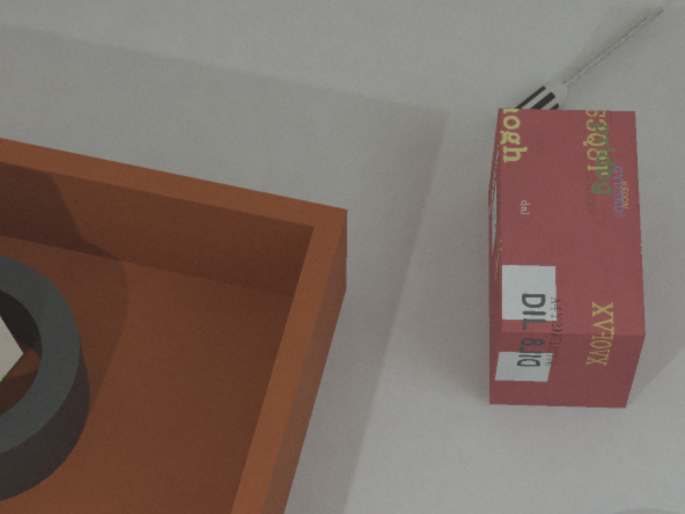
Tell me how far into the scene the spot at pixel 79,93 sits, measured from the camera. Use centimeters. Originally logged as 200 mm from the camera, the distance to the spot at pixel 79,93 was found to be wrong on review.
Approximately 111.4 cm.
